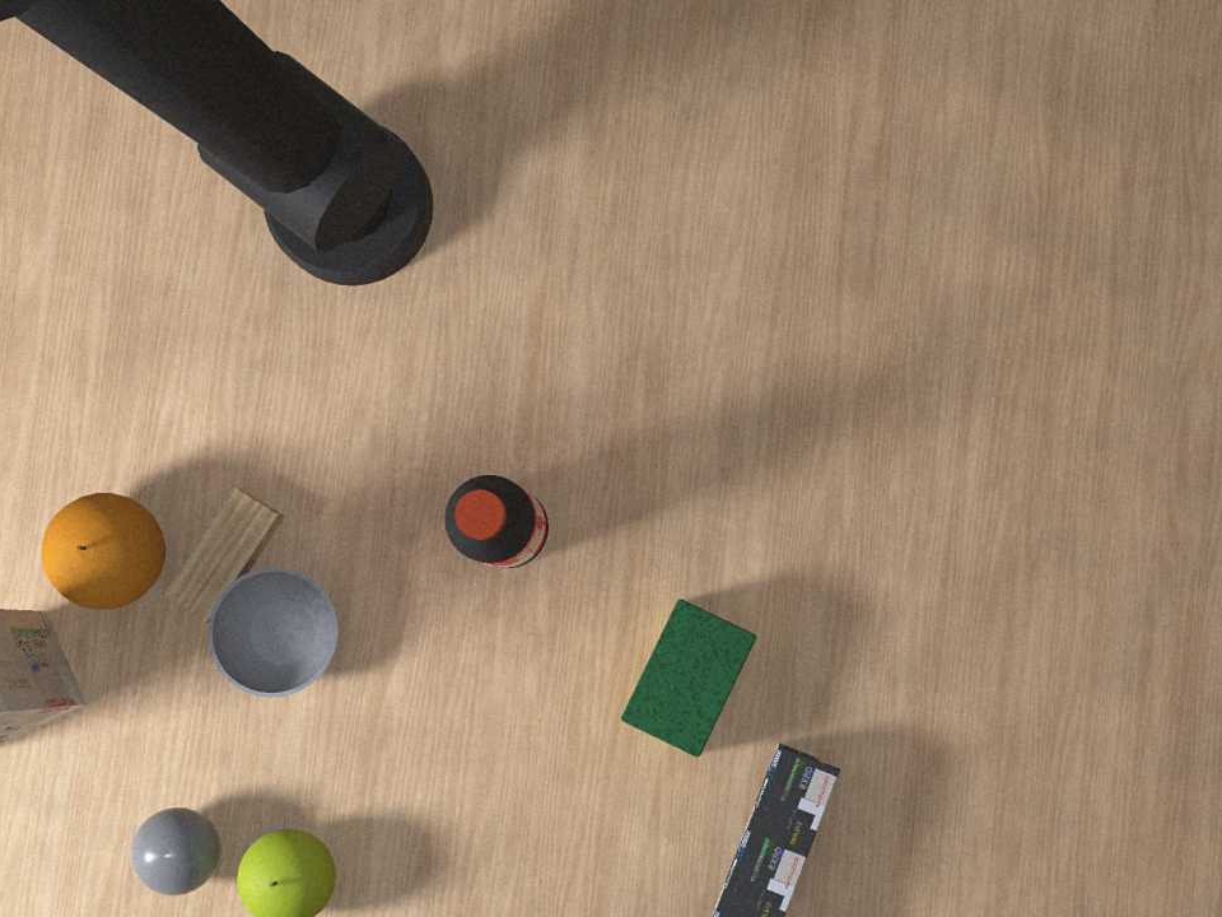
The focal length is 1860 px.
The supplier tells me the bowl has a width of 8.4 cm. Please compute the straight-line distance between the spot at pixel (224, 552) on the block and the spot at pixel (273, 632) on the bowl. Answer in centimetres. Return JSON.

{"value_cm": 6.2}

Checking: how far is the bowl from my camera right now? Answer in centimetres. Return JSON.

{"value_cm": 123.9}

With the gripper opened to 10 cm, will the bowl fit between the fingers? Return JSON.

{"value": true}

